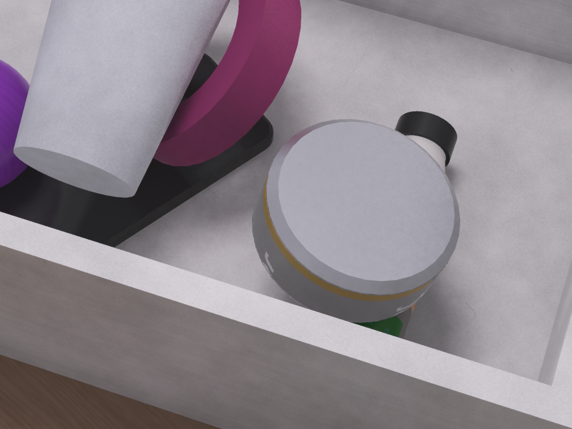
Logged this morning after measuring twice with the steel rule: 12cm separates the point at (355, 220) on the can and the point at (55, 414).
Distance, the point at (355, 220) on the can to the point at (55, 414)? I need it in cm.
12cm
